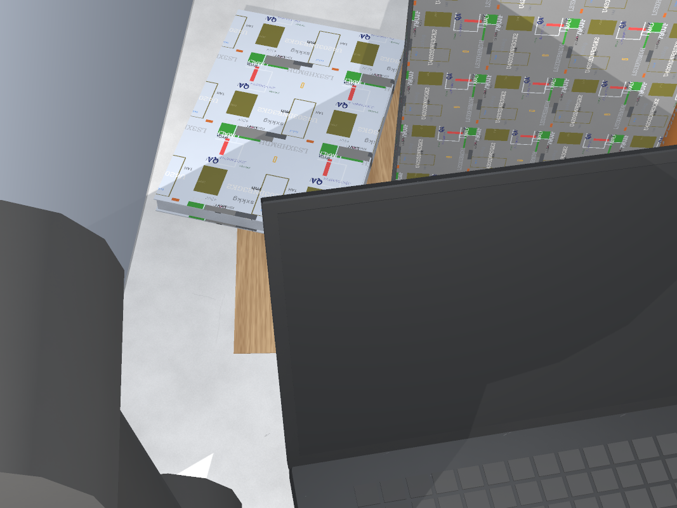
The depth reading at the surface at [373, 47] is 1.033m.
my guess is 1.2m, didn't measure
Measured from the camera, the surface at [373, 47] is 1.033m away.
